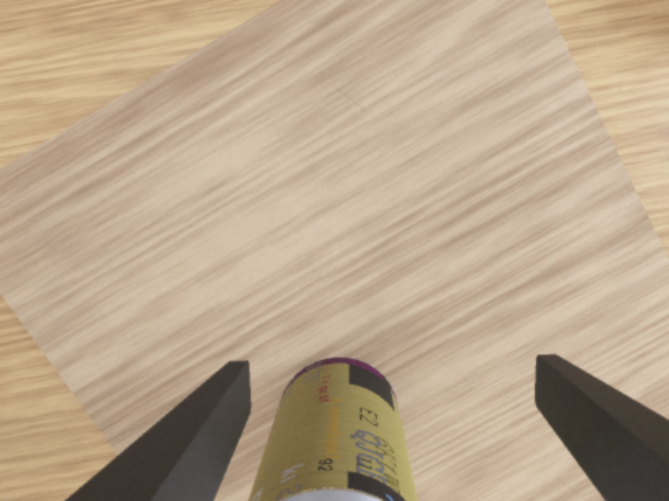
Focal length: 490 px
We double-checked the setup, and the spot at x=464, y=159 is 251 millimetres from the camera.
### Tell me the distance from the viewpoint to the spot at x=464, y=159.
The camera is 251 millimetres from the spot at x=464, y=159.

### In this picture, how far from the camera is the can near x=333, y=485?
That's 155 millimetres.

